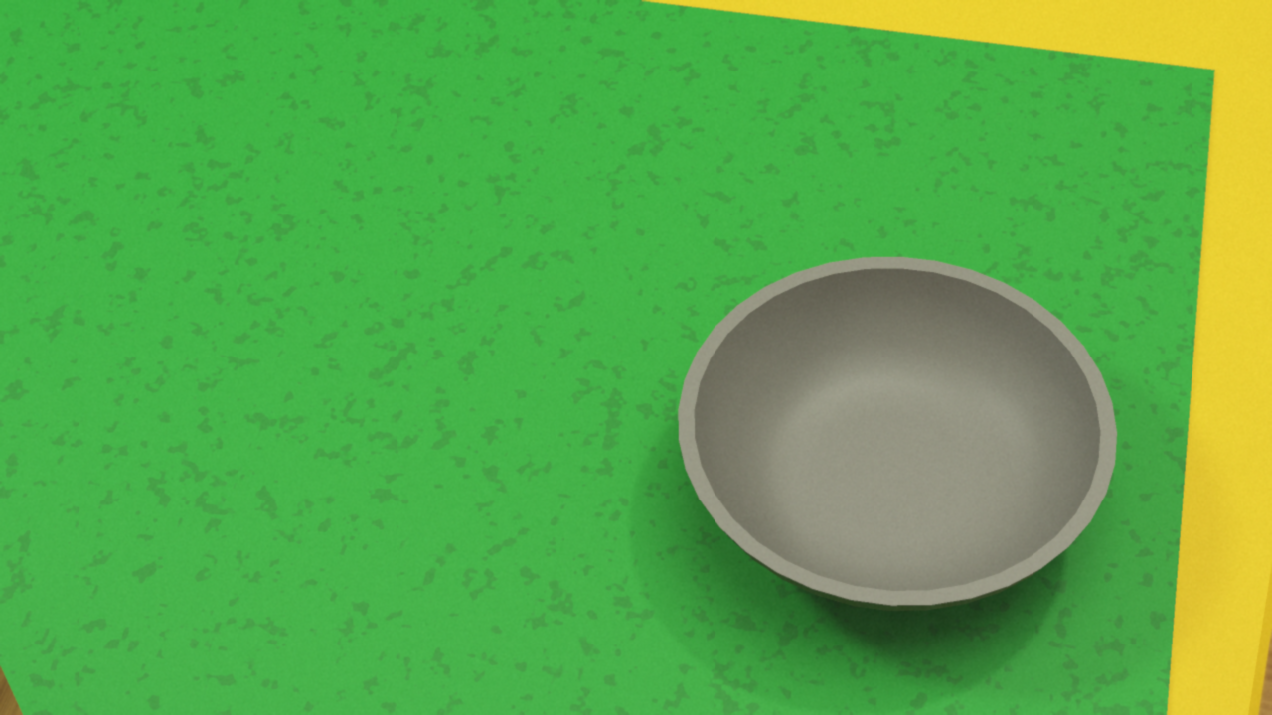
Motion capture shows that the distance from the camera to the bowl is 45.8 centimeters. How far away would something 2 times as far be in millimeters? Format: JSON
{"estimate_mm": 916}
